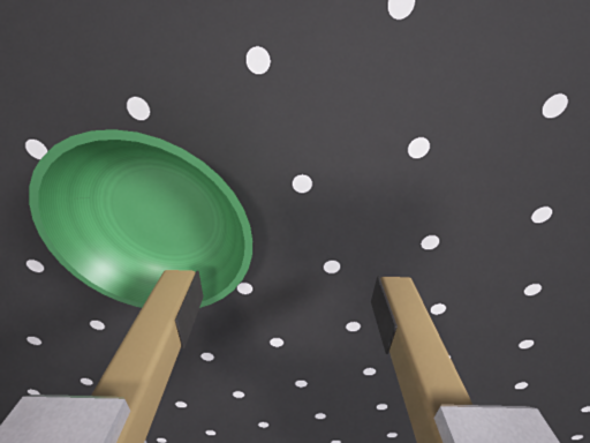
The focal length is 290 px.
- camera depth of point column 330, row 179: 4.7 in
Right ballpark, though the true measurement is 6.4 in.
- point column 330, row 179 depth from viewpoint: 6.4 in
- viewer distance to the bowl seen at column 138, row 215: 6.7 in
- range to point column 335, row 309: 8.6 in
